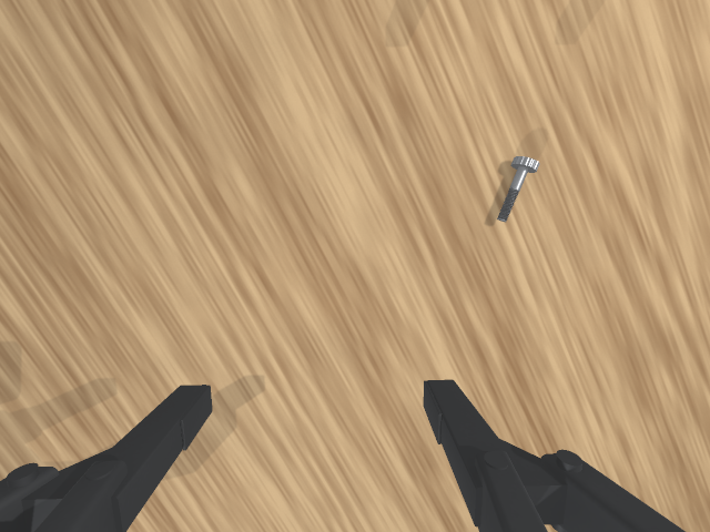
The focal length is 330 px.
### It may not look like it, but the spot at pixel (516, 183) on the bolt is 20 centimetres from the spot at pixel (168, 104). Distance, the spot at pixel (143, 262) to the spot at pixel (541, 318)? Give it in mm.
249 millimetres

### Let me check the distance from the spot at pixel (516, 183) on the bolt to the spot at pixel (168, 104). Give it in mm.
200 millimetres

